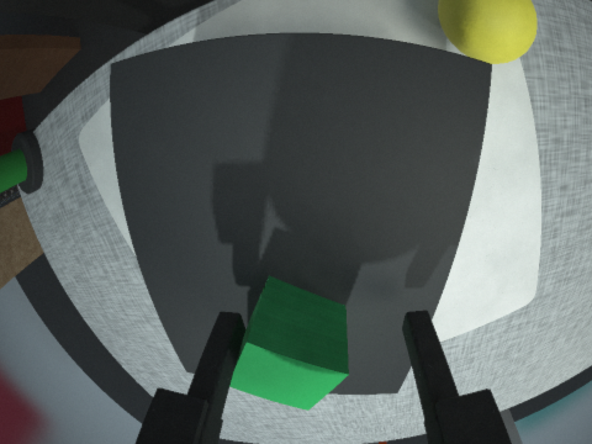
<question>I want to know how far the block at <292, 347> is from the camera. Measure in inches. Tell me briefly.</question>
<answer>The range from the camera to the block at <292, 347> is 4in.</answer>
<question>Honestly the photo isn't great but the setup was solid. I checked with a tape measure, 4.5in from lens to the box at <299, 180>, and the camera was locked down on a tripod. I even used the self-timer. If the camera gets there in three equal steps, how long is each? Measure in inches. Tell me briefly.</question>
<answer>That comes to 1.5in.</answer>
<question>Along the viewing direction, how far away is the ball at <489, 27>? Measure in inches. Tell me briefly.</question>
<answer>The camera sees the ball at <489, 27> at a depth of 3.5in.</answer>
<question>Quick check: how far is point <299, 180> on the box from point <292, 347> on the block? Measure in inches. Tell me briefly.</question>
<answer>The straight-line distance between point <299, 180> on the box and point <292, 347> on the block is 2.8in.</answer>
